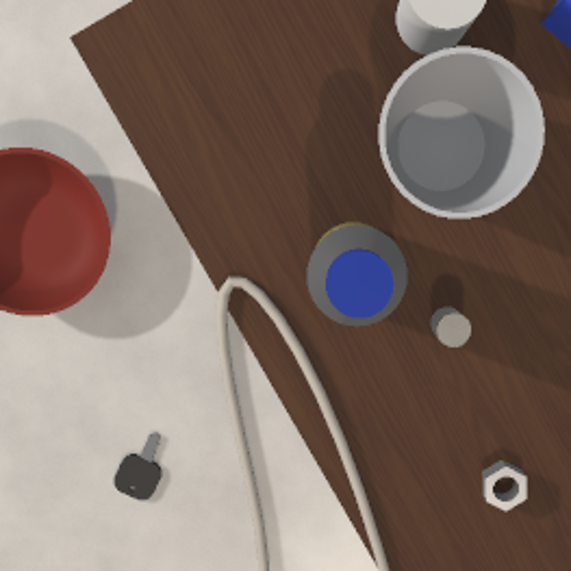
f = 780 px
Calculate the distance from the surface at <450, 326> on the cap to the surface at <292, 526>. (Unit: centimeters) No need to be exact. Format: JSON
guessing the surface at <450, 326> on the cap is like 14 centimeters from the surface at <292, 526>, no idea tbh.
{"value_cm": 17}
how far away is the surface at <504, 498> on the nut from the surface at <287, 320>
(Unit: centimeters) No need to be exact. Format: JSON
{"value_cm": 18}
